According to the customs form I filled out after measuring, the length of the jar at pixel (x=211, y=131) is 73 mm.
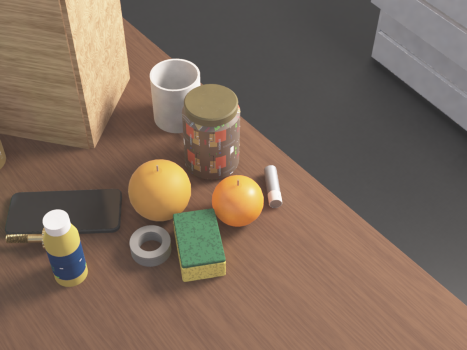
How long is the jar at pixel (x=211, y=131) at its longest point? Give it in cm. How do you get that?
Physical size = 7.3 cm (given)
So the length is 7.3 cm.
